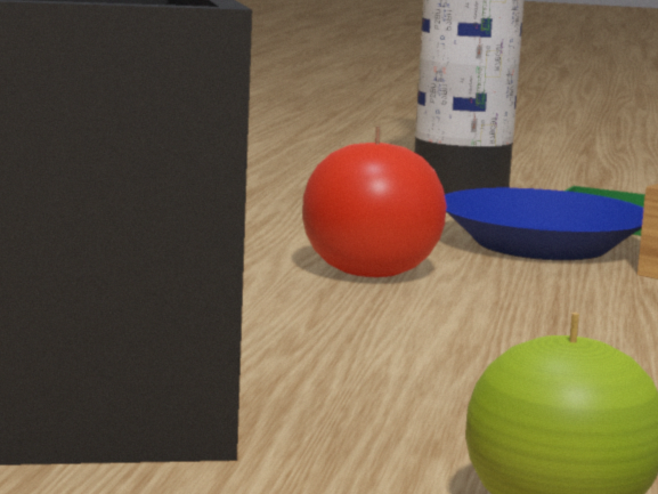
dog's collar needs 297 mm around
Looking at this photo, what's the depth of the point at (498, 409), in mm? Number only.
484
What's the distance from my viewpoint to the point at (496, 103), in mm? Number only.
1085
